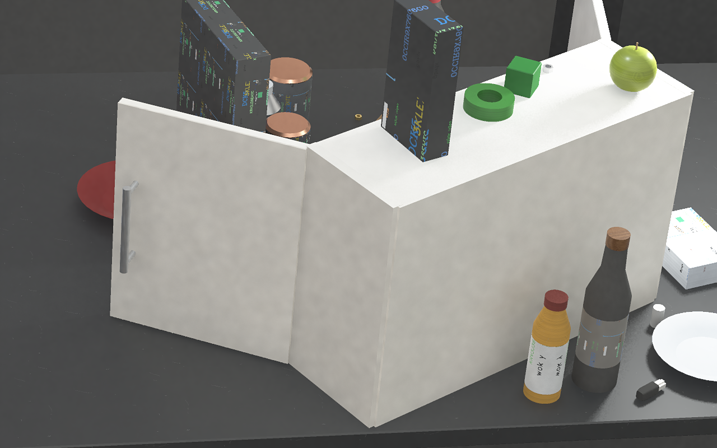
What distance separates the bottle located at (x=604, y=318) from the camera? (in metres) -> 3.2
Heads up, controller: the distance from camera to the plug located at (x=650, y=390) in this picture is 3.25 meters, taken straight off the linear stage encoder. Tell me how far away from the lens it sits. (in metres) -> 3.25
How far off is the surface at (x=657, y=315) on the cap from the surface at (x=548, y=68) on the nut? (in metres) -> 0.38
